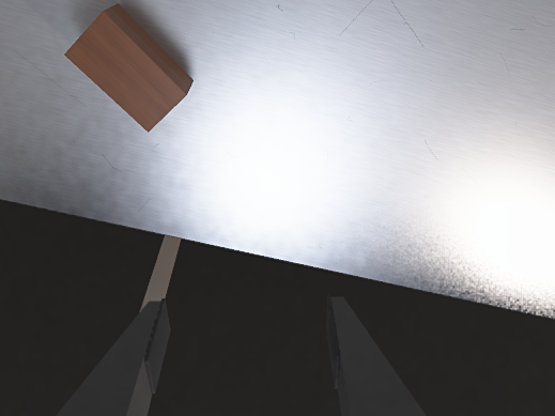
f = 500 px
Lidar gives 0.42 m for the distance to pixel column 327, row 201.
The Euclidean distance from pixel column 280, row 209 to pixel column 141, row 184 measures 0.116 m.
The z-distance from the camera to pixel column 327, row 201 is 0.42 m.
